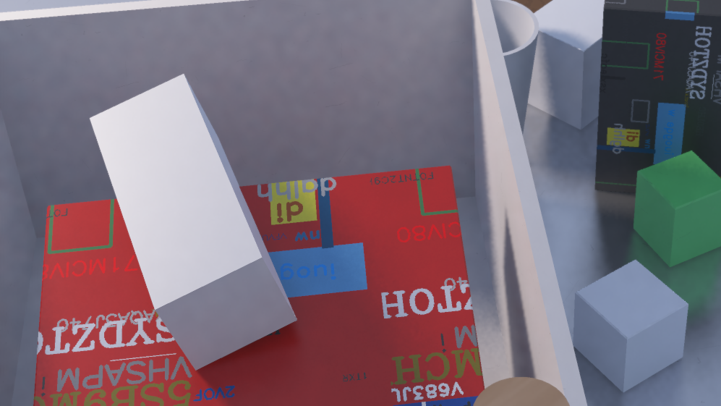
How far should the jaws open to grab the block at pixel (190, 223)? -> 5.7 centimeters.
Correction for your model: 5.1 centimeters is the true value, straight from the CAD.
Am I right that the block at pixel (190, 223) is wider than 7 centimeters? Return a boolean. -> False
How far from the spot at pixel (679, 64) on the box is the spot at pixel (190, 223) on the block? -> 30.6 centimeters.
